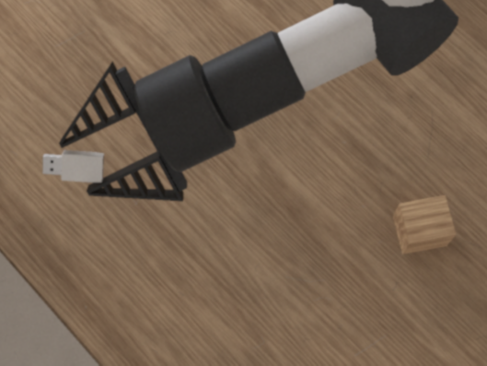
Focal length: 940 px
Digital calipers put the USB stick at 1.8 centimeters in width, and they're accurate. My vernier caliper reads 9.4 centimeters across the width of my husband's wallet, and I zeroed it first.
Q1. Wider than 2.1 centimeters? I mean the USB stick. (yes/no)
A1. no

